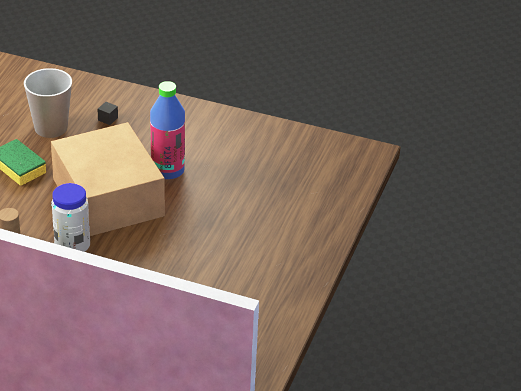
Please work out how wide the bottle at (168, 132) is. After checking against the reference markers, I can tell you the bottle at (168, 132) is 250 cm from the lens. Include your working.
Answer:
Distance from the camera = 250.0 cm, as given
Edge pixels: (150, 130), (184, 130)
Size in the image = 184 − 150 = 34 px
Focal length ≈ 1470 px
Actual size = distance from the camera × size in the image ÷ focal length = 250.0 × 34 ÷ 1470 = 5.8 cm
